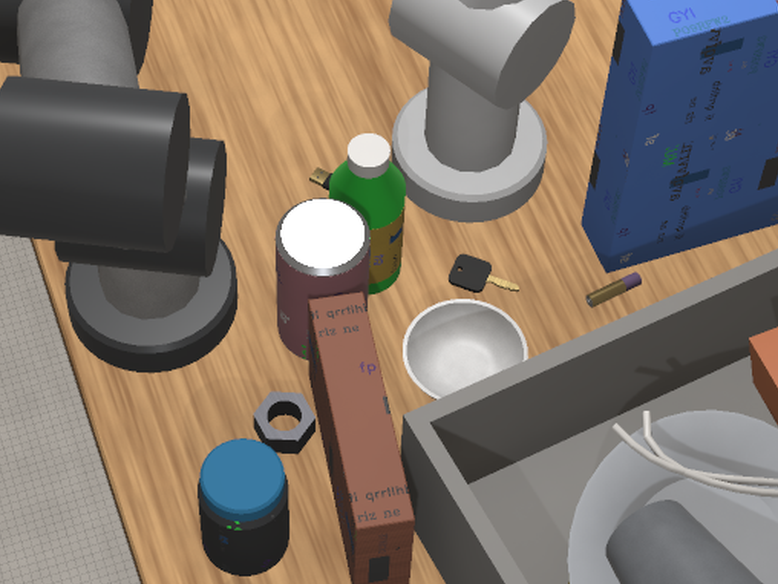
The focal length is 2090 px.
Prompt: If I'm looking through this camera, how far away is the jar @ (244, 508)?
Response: About 1.36 meters from the camera.

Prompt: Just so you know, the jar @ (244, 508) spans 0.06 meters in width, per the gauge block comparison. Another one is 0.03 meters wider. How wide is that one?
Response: Going by the figure you gave, it's 0.09 meters.

